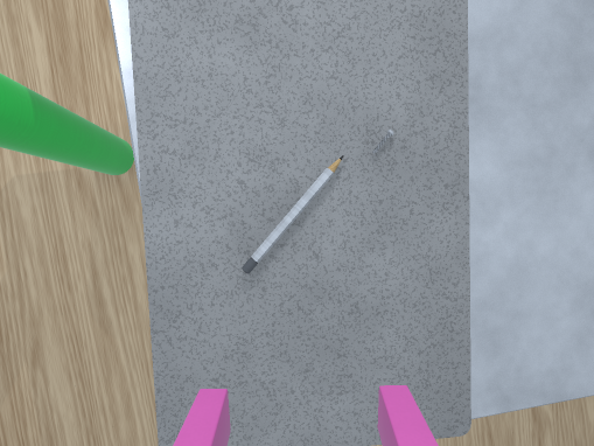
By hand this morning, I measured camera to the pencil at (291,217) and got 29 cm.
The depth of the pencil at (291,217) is 29 cm.
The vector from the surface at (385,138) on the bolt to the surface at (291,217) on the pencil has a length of 9.1 cm.
